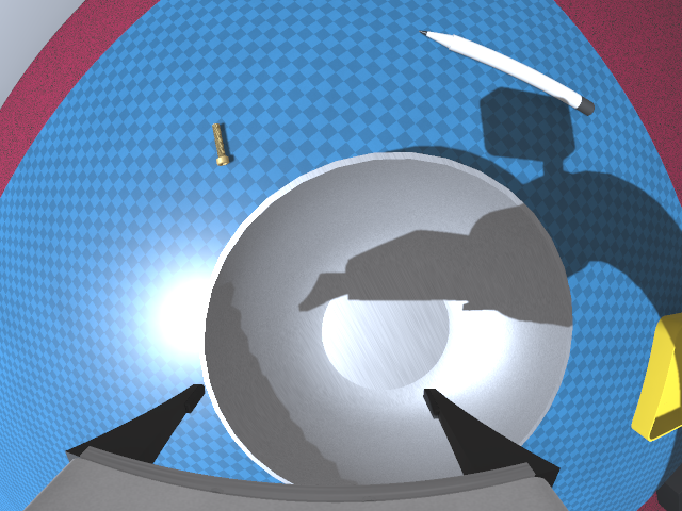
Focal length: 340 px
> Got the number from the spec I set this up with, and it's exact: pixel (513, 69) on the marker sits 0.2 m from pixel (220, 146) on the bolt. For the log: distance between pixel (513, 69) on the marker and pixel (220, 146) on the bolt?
0.2 m.
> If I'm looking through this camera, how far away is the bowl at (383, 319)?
0.201 m.
